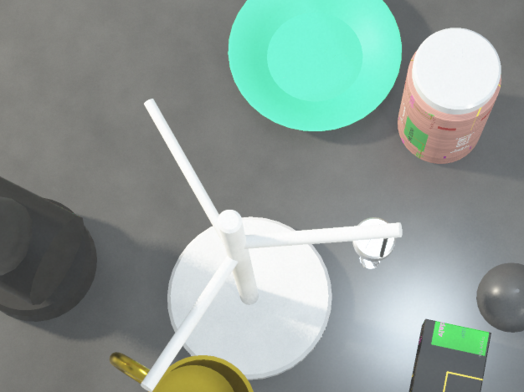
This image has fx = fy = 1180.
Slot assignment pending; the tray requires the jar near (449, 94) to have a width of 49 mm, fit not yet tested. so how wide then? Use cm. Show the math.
Depth ≈ 90.9 cm
Endpoints: (406, 81), (490, 109)
Size in the image = √((490 − 406)² + (109 − 81)²) = 89 px
True size = depth × size in the image / focal length = 90.9 × 89 / 1180 = 6.9 cm
